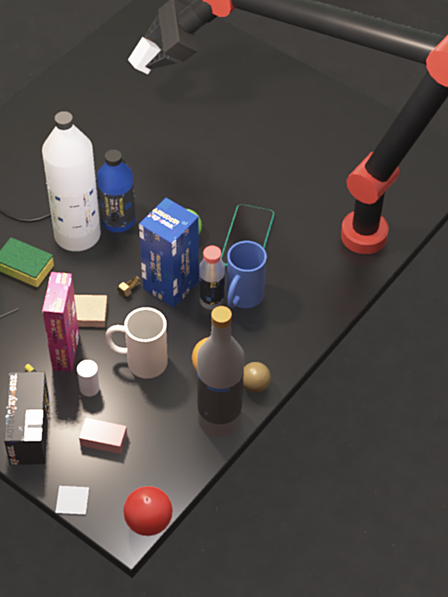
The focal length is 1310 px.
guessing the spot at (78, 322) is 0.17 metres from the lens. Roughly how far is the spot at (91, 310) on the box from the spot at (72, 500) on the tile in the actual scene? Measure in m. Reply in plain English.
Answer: Estimated: 0.37 metres.
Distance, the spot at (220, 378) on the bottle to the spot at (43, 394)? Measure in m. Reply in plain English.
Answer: That's roughly 0.31 metres.
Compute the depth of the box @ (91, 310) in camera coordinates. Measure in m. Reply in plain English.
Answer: About 2.35 metres.
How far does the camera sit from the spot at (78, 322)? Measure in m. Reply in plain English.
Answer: 2.35 metres.
